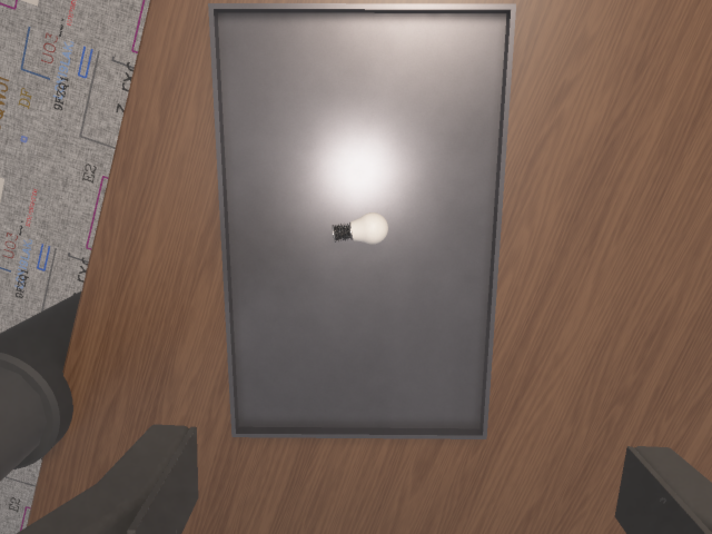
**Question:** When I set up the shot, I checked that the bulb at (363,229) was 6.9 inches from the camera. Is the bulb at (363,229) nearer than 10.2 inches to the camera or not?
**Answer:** yes

